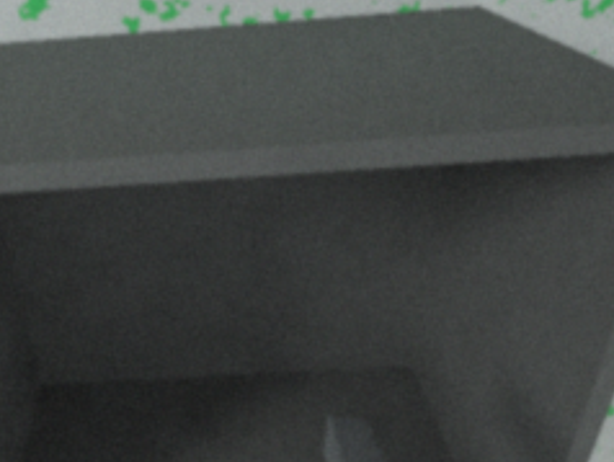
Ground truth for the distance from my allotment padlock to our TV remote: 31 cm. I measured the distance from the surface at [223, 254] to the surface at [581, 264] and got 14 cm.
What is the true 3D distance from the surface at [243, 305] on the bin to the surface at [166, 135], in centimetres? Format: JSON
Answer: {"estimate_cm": 16.1}
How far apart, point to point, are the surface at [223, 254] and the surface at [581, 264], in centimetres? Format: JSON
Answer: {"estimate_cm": 14}
